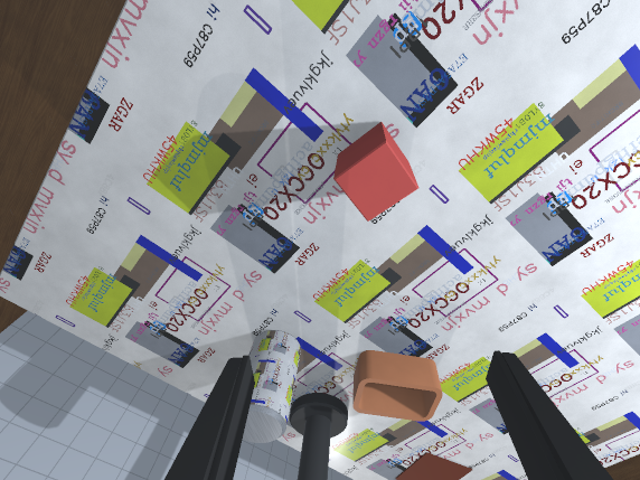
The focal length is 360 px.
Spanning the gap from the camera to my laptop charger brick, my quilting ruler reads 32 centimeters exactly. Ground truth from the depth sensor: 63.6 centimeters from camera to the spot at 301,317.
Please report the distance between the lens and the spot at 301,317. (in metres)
0.636 m
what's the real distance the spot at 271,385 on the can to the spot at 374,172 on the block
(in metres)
~0.359 m
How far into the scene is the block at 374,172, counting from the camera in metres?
~0.393 m
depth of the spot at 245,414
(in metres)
~0.148 m
